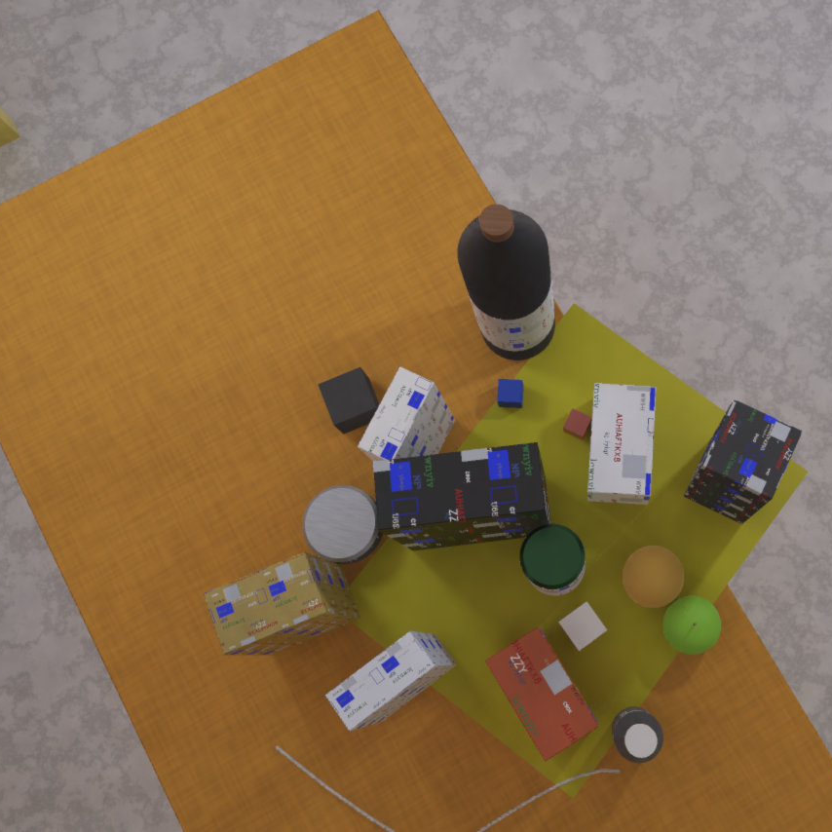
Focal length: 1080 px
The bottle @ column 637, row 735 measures 4.6 centimetres across.
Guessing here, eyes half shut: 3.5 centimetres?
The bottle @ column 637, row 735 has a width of 4.6 centimetres.
